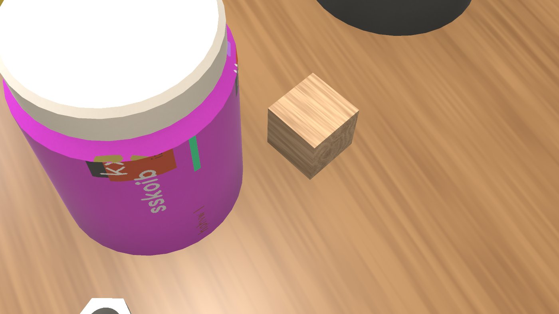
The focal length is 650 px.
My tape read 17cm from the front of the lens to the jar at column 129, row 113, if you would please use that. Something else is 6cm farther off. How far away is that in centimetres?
23
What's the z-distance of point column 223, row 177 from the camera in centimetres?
22.7
